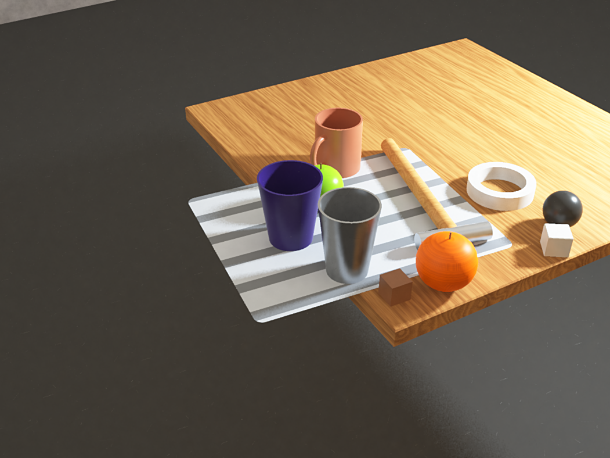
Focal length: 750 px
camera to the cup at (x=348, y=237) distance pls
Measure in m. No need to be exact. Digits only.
0.96

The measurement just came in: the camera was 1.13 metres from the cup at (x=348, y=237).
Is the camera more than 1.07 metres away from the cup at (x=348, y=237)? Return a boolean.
True

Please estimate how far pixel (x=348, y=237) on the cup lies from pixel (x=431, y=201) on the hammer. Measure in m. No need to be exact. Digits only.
0.27

